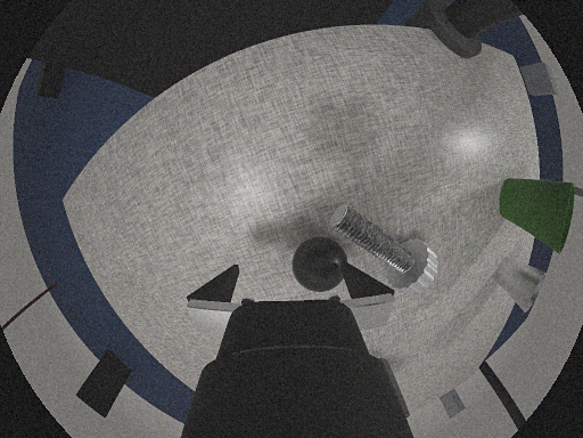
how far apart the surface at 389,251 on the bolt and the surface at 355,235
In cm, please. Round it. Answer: 3 centimeters or so.
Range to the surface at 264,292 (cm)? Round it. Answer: The camera is 18 centimeters from the surface at 264,292.
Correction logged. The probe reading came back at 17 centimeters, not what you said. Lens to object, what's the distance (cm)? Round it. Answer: 17 centimeters, as you mentioned.
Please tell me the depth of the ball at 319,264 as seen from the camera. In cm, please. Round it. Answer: The depth is 12 centimeters.
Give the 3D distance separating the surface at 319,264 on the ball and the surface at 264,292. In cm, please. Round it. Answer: I get 8 centimeters.
